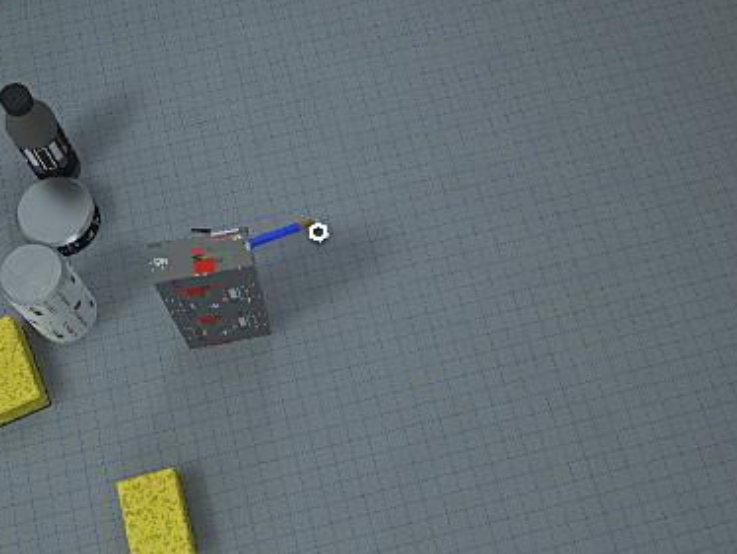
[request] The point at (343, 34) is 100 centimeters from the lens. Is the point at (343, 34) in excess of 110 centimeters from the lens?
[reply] No.
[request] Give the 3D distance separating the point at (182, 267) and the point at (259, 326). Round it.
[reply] 15 centimeters.
